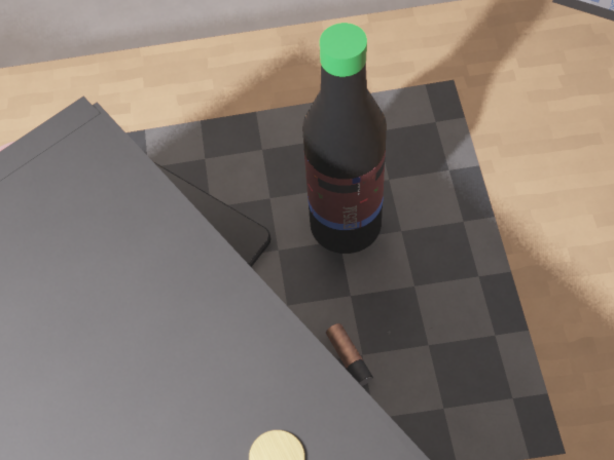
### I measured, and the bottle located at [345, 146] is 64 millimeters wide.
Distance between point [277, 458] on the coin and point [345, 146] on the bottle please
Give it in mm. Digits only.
324

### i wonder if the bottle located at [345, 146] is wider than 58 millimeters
Yes.

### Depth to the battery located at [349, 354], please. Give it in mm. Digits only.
813

